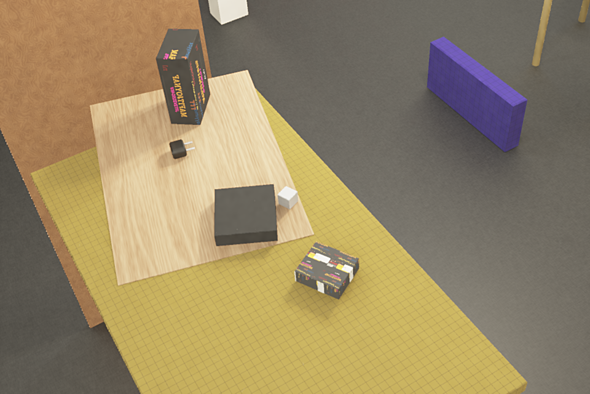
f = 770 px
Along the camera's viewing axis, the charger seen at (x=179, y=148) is 1.515 m out.
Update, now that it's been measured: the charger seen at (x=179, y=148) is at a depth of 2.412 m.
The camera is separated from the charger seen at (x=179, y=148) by 2.412 m.
